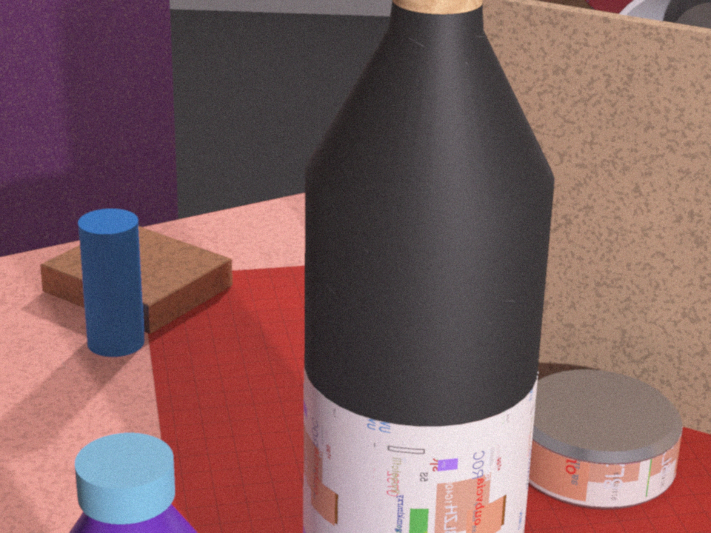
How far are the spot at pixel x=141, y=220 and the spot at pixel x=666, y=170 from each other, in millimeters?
1465 mm
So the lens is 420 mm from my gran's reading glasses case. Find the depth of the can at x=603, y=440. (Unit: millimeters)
720 mm
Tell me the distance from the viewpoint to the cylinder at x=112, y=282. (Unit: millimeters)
828 mm
